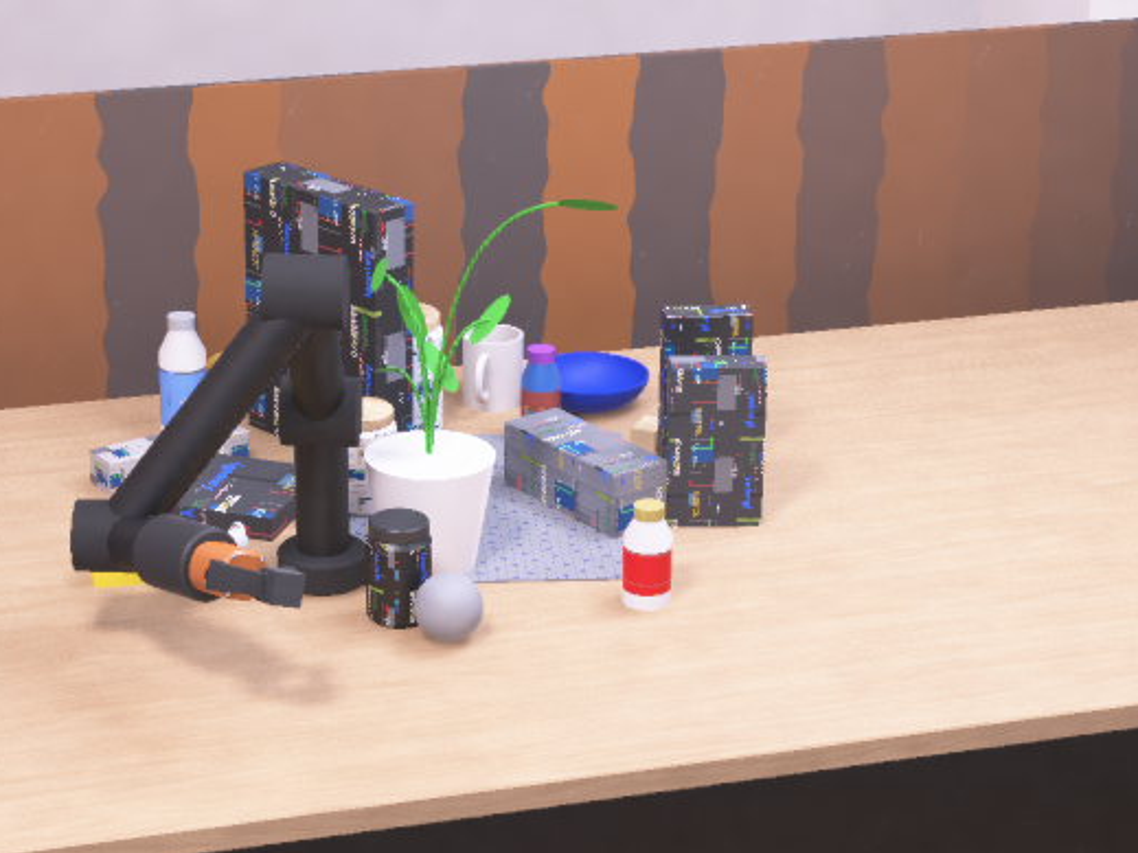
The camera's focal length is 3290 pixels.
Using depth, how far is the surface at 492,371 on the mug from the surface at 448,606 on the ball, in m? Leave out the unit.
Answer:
0.63
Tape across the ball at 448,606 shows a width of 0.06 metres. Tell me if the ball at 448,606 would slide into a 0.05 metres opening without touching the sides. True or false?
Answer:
False
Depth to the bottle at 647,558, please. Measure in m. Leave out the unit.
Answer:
2.98
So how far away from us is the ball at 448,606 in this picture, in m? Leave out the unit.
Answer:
2.9
